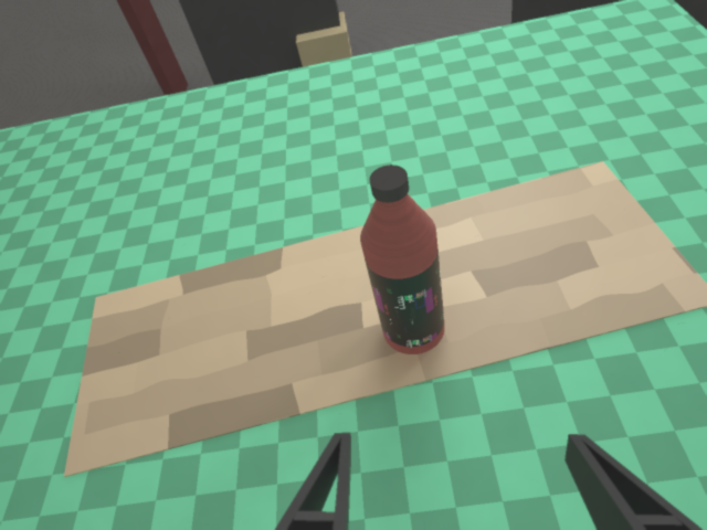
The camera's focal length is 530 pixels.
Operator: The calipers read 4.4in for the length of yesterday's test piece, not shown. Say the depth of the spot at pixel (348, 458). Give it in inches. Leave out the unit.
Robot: 4.1
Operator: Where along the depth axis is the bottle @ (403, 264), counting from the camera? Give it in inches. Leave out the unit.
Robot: 17.3
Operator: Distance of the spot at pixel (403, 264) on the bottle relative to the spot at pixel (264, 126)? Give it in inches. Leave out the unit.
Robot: 20.9
